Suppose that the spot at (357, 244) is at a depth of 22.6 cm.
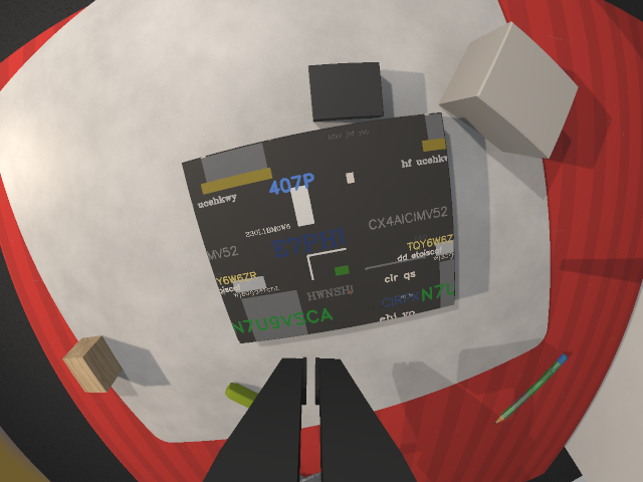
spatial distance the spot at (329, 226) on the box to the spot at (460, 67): 16.5 cm
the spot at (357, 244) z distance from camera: 22.6 cm
